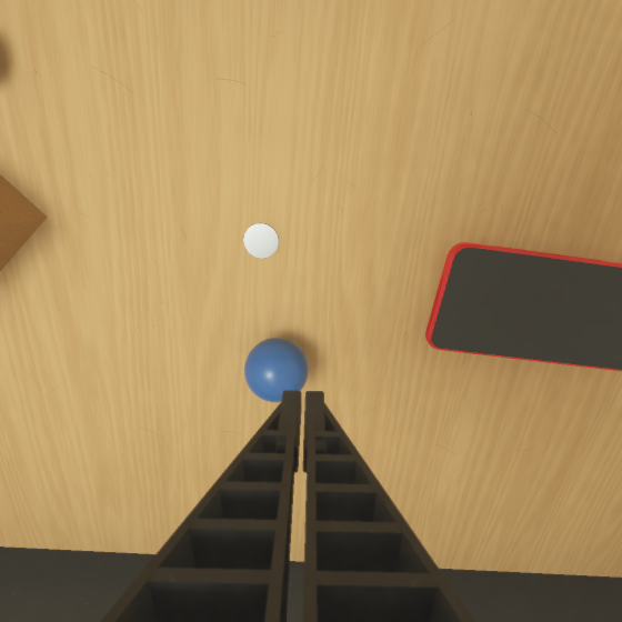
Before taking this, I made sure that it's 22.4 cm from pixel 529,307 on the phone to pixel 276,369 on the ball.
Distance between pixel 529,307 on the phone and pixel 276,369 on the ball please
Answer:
22.4 cm
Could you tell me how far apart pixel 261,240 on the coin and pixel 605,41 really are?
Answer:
Roughly 28 cm
